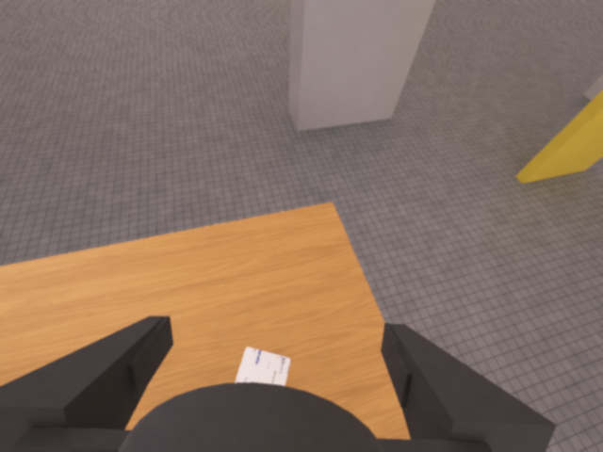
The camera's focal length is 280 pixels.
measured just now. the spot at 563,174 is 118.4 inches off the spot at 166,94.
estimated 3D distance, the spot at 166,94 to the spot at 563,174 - 118.4 inches
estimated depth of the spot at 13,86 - 84.8 inches
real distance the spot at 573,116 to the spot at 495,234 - 66.8 inches
